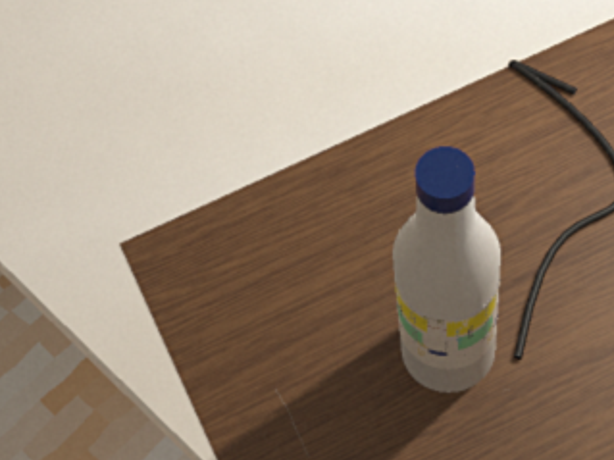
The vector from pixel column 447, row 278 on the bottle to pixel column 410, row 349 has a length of 11.2 cm.
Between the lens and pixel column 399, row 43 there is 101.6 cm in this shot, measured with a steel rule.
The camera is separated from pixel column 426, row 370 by 86.8 cm.
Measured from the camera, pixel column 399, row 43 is 101.6 cm away.
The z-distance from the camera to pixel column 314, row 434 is 88.7 cm.
